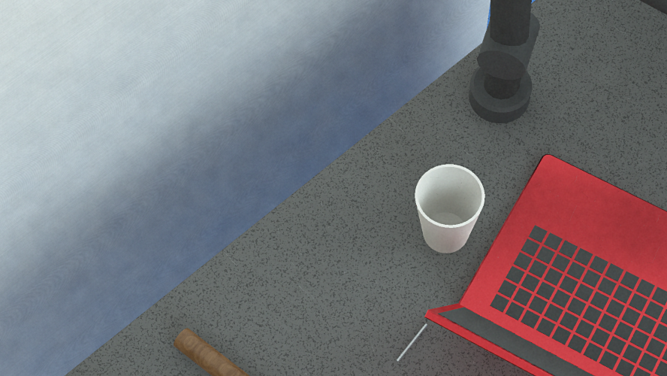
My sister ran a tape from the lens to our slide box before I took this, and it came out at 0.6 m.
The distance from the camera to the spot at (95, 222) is 1.58 m.
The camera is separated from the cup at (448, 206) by 1.32 m.
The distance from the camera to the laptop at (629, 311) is 1.26 m.
